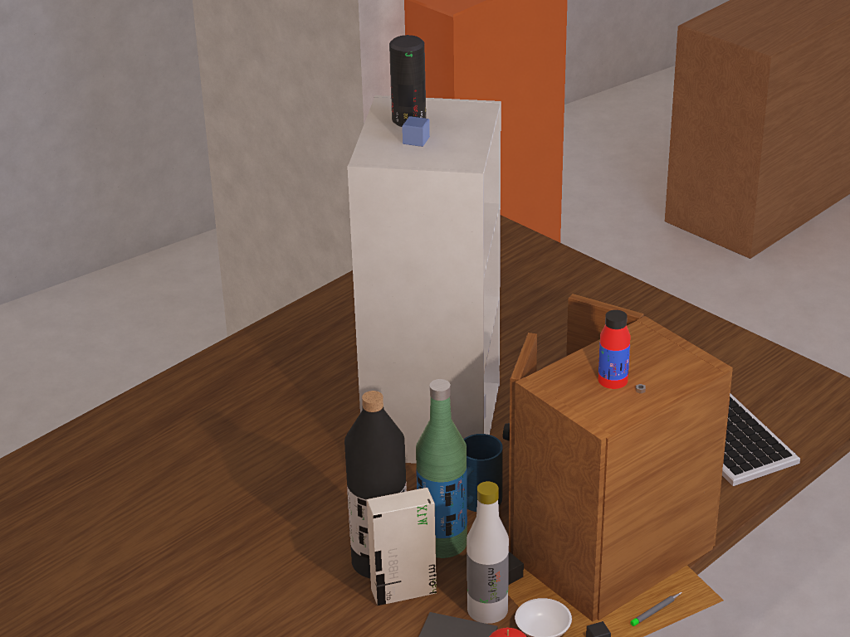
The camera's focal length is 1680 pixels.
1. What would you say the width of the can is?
5 cm
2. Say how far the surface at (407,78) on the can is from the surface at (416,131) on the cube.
8 cm
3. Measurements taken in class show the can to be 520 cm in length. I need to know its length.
It looks closer to 12 cm, so I'd double-check that 520 cm.
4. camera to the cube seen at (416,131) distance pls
252 cm
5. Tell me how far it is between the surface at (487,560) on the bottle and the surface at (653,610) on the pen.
27 cm
